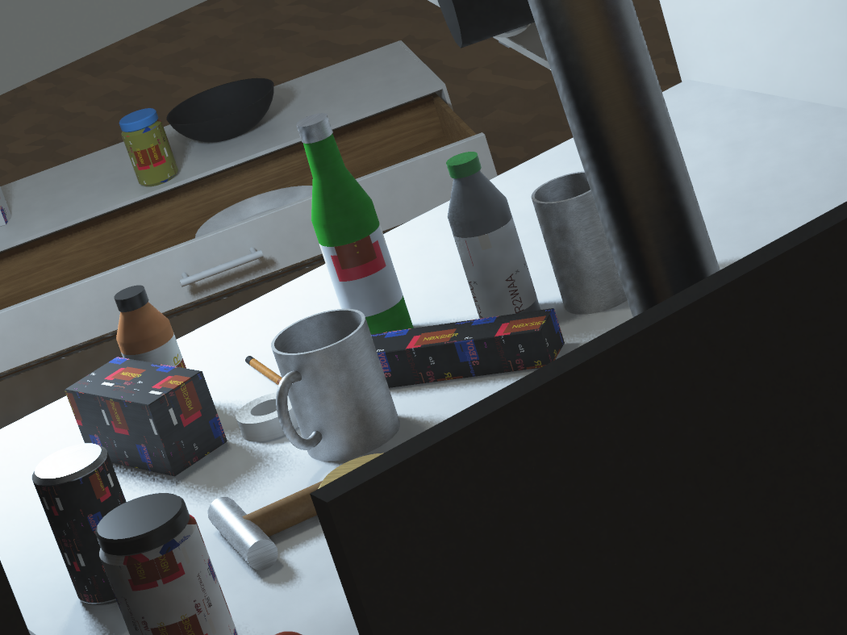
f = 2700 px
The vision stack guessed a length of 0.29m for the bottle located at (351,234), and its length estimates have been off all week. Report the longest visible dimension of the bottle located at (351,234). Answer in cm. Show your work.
Depth ≈ 251.2 cm
Edge pixels: (310, 115), (382, 332)
Size in the image = √((382 − 310)² + (332 − 115)²) = 229 px
Real size = depth × size in the image / focal length = 251.2 × 229 / 2700 = 21.3 cm
